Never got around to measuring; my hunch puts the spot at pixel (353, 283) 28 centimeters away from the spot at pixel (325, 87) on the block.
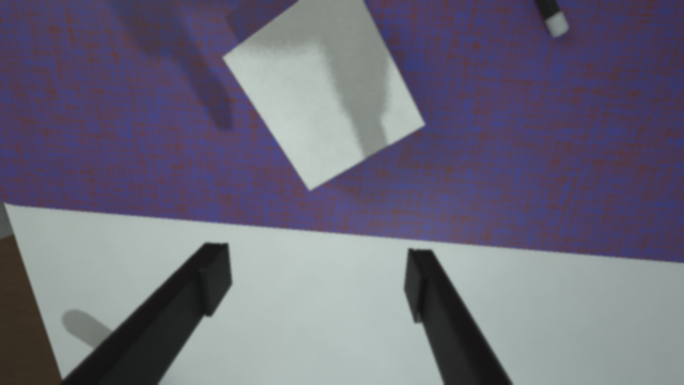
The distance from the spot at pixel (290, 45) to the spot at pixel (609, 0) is 15.7 centimeters.
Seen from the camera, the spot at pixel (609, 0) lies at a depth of 13.8 centimeters.
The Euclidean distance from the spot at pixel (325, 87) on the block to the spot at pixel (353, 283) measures 13.4 centimeters.
